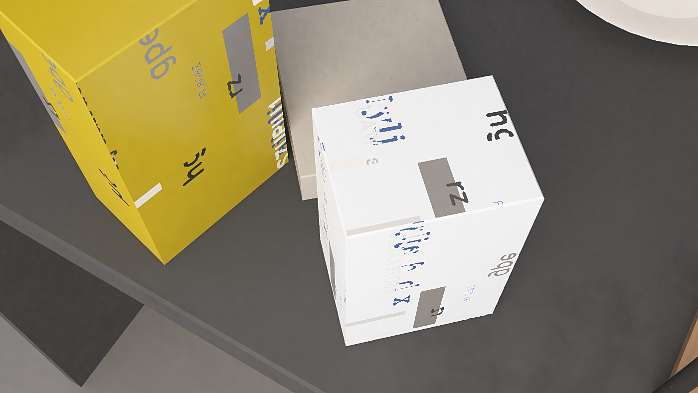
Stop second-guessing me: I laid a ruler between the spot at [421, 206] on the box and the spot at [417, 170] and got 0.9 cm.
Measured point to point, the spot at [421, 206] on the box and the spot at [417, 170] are 0.9 cm apart.
